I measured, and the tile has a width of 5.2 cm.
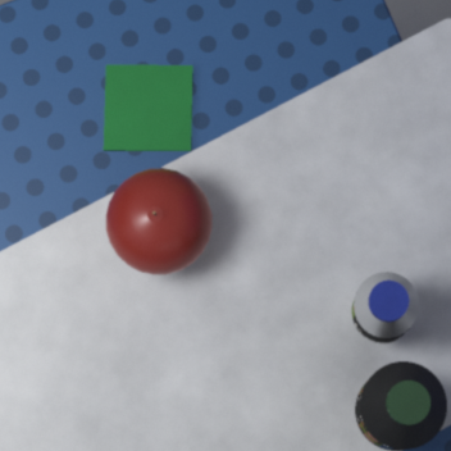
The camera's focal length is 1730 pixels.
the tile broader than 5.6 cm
Nope

